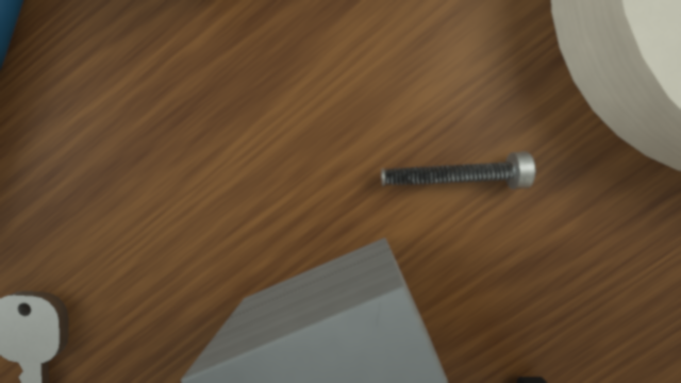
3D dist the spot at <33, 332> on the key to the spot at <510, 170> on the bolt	13.7 cm.
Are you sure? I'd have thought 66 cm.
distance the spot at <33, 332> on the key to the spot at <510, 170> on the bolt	13.7 cm.
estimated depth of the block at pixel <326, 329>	6.6 cm.
